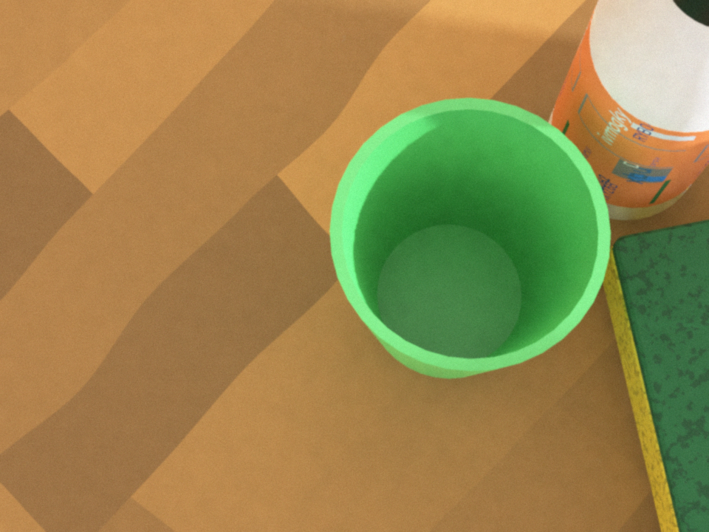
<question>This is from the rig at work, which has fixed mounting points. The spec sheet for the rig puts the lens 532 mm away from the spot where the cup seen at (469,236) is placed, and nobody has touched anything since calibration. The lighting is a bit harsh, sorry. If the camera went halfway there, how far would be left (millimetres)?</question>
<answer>266 mm</answer>
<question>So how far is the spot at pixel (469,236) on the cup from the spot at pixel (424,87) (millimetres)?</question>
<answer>about 55 mm</answer>
